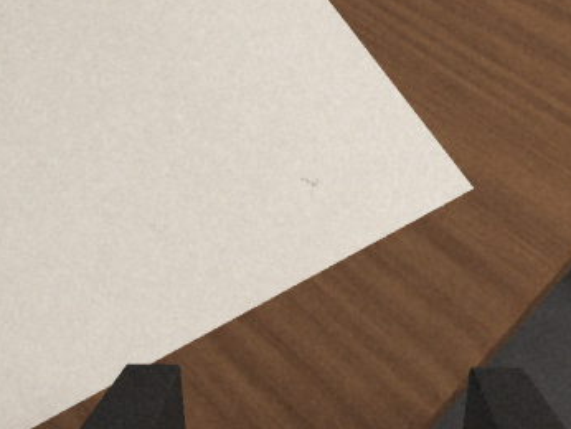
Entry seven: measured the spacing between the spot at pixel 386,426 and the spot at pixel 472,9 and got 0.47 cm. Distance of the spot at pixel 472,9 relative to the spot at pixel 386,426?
About 10.7 cm, going by the photo. Is 0.47 cm a typo?
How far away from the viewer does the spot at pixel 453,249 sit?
13 cm.
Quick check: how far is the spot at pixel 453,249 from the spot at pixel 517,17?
6.7 cm.
